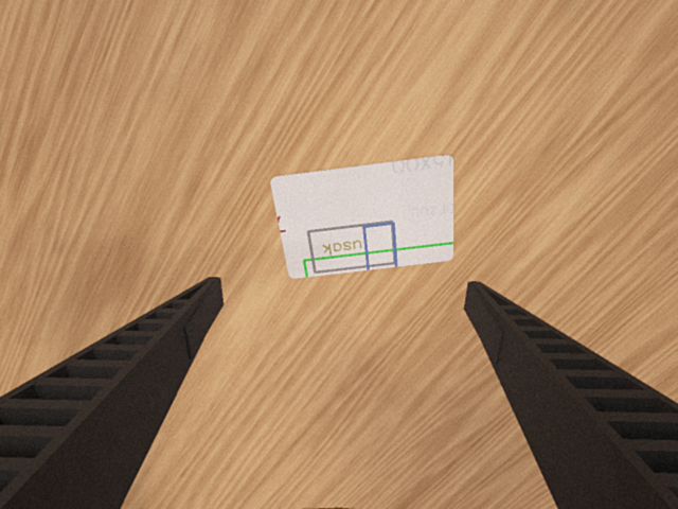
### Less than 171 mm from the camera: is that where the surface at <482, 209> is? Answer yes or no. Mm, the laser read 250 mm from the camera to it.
no

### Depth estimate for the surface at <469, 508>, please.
The camera is 374 mm from the surface at <469, 508>.

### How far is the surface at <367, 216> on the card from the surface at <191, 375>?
190 mm

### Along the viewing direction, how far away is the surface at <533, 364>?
That's 115 mm.

